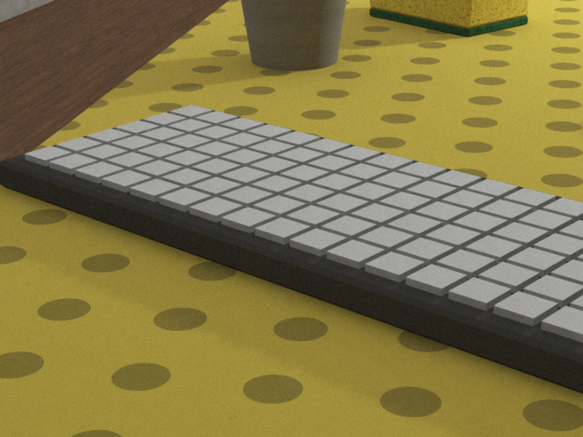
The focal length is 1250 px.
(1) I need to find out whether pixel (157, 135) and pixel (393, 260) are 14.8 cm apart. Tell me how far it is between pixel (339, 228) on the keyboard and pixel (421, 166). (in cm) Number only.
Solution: 8.7
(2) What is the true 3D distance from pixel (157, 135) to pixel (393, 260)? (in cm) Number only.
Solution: 19.4
